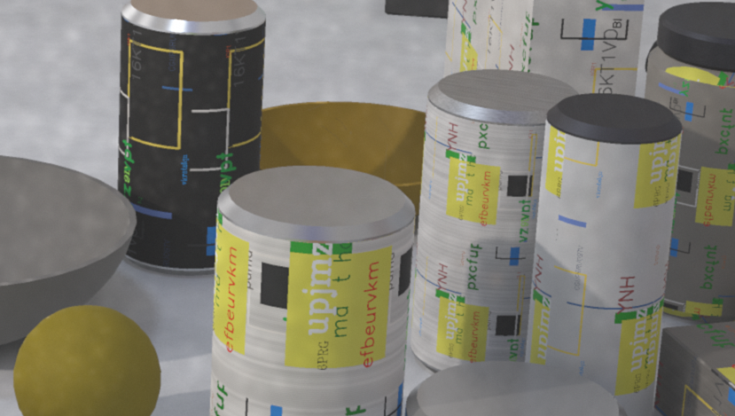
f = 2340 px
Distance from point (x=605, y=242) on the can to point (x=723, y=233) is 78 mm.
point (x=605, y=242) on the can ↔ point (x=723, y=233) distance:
78 mm
